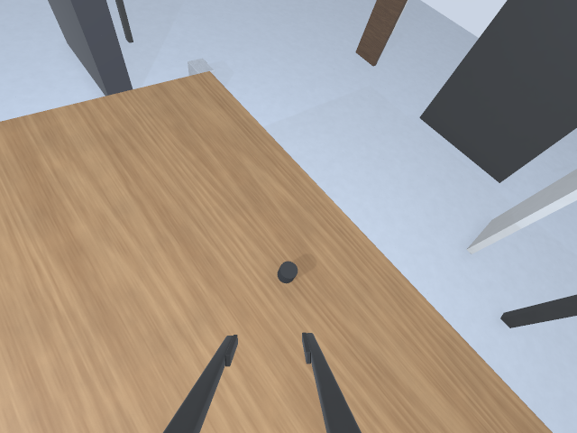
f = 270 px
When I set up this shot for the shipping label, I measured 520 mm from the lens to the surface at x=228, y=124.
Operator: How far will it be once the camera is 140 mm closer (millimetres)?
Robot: Going by the figure you gave, it's 380 mm.
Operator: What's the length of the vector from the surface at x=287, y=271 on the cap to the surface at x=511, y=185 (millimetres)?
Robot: I get 2467 mm.
